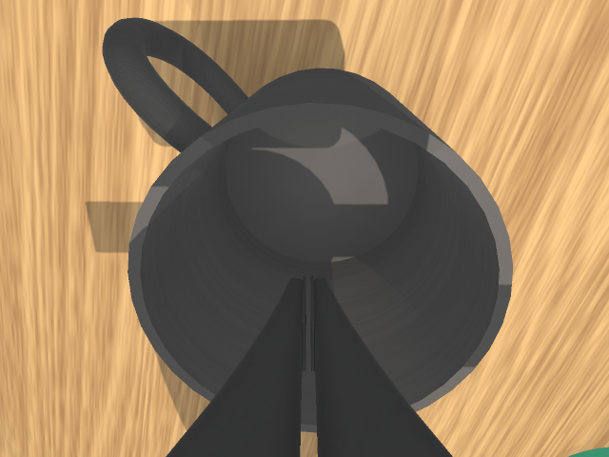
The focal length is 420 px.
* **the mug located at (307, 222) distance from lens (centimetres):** 20
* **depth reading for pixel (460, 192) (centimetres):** 11
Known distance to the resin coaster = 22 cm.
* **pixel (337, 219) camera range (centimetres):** 19
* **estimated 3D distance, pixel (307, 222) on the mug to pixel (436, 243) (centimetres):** 7
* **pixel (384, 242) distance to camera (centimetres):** 20
